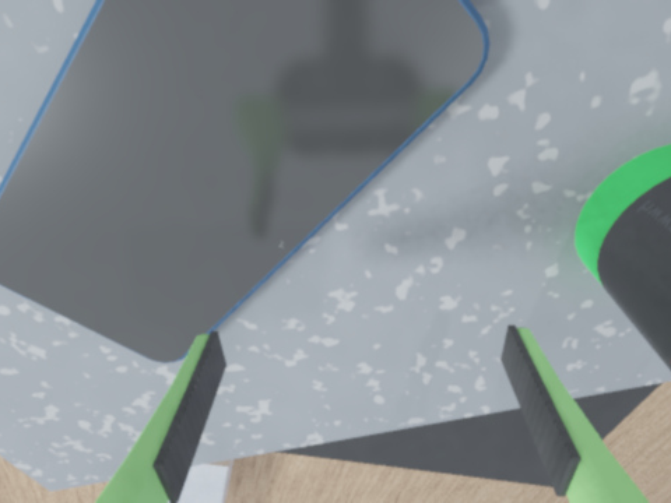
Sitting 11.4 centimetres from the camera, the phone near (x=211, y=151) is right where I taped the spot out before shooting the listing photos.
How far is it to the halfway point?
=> 5.7 centimetres
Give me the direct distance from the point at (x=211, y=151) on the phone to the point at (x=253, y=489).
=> 207 centimetres
